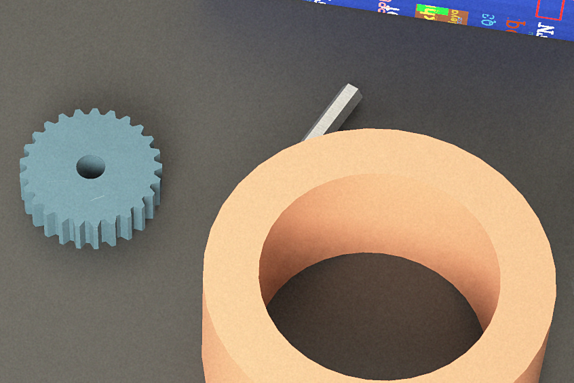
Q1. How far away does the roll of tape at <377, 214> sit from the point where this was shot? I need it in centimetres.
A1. 92.2 centimeters

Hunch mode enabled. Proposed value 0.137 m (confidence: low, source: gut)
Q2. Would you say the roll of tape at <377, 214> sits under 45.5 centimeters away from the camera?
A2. no

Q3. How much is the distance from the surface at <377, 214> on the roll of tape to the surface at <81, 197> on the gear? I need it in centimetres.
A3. 9.9 centimeters

